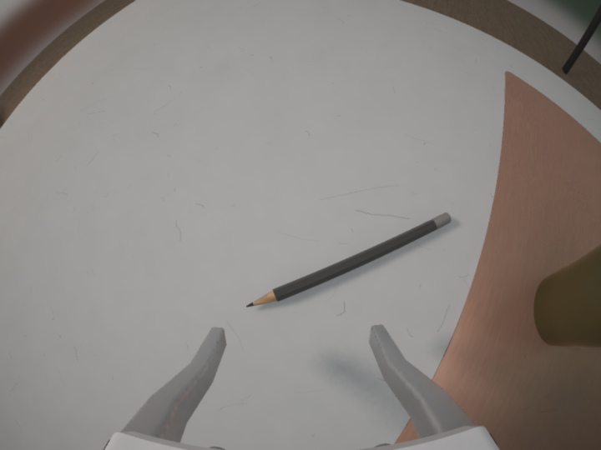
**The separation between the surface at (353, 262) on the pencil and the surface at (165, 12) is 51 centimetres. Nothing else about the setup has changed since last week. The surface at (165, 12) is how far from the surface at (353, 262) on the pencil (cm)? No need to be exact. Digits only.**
51

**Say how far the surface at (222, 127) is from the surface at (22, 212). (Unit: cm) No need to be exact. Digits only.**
25

